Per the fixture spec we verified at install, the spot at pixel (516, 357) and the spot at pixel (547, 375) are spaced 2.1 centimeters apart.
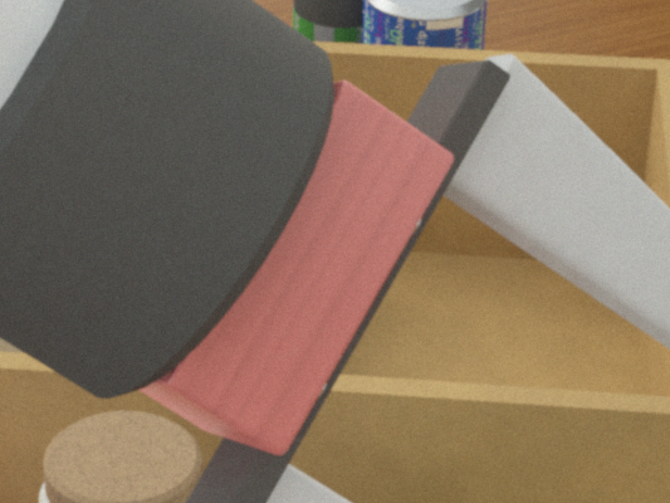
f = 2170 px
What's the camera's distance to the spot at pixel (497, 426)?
89.4 centimeters from the camera.
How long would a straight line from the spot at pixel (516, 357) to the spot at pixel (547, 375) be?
I get 2.1 centimeters.
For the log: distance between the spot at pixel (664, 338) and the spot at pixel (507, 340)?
I get 69.6 centimeters.
